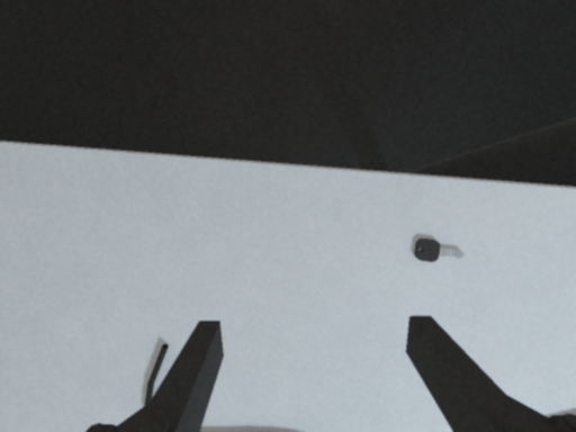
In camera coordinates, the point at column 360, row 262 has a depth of 22.6cm.
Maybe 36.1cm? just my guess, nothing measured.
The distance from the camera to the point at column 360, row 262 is 22.6cm.
